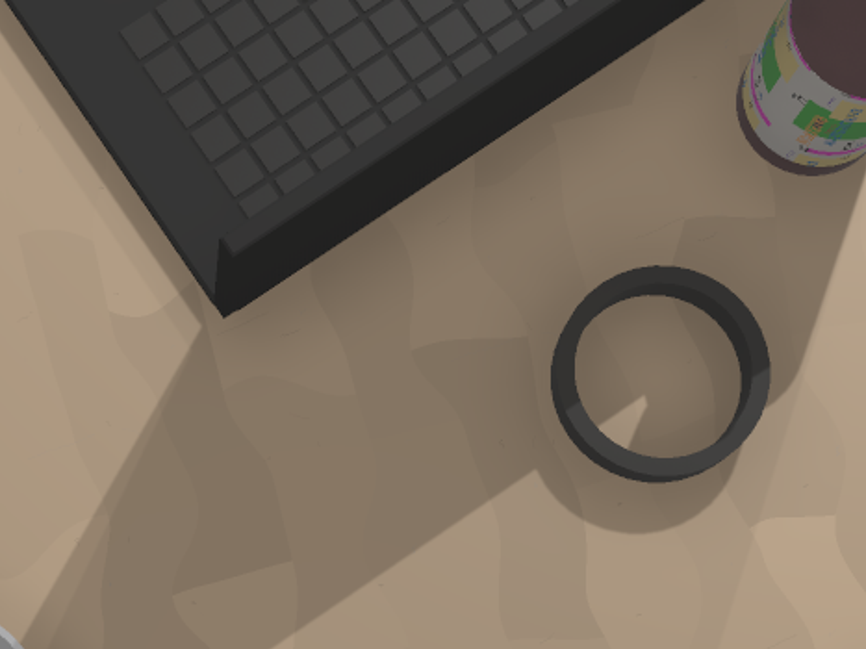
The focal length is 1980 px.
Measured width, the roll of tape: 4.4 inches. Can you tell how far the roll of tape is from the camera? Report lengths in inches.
40.8
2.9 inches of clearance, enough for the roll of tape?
No
